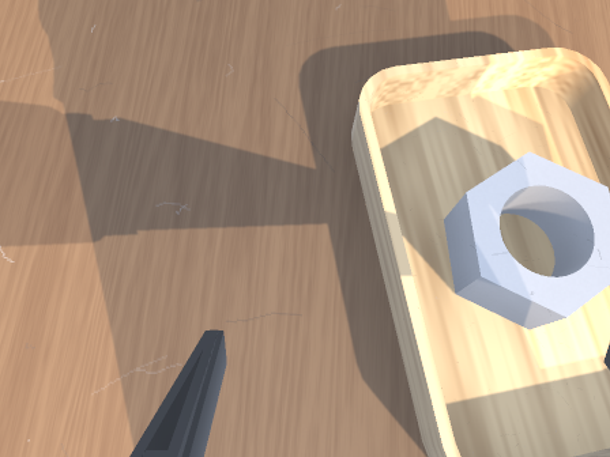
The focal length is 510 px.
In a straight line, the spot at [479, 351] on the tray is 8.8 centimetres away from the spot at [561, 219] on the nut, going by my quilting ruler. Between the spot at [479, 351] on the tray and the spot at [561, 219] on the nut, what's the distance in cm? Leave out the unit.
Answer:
8.8
